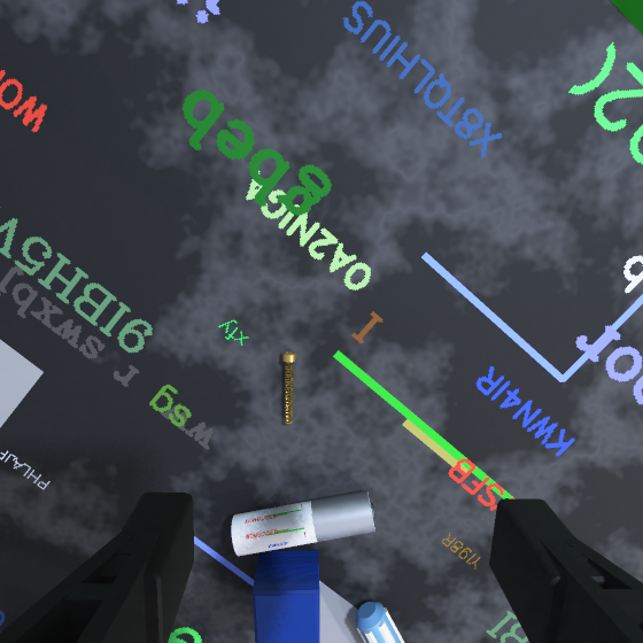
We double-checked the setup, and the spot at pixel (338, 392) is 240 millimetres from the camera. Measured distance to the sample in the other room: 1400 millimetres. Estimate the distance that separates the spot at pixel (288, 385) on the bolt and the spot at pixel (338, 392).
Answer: approximately 26 millimetres
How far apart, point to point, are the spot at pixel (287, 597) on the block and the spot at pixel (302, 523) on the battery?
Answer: approximately 34 millimetres
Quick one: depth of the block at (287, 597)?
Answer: approximately 226 millimetres
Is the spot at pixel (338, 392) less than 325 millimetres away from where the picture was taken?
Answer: yes
